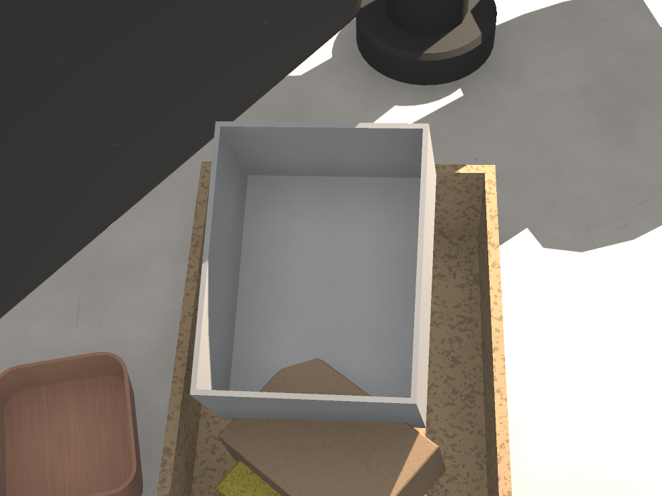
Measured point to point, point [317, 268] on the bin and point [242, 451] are 12.3 centimeters apart.
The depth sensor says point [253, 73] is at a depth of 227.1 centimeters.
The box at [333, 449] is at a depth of 75.1 centimeters.
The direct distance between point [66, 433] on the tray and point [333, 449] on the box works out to 19.1 centimeters.
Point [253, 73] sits 227.1 centimeters from the camera.
